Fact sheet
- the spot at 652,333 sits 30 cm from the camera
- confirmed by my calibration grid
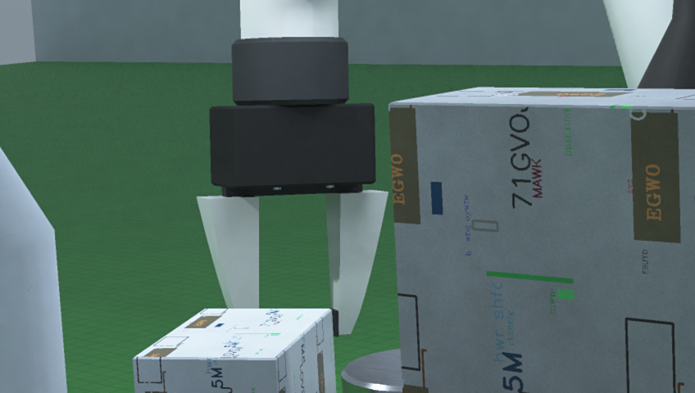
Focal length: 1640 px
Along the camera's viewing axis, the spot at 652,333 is 30 cm out.
